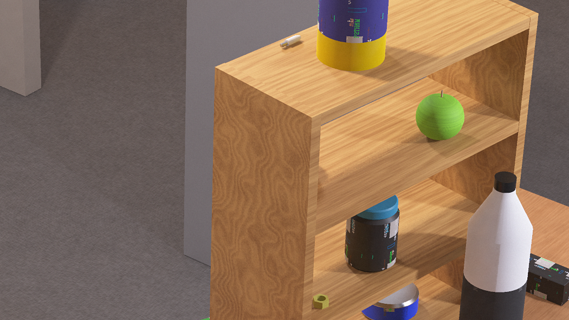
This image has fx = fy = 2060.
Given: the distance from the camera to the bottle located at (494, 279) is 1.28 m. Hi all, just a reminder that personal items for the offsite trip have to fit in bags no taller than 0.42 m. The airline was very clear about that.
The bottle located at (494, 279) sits 1.28 m from the camera.
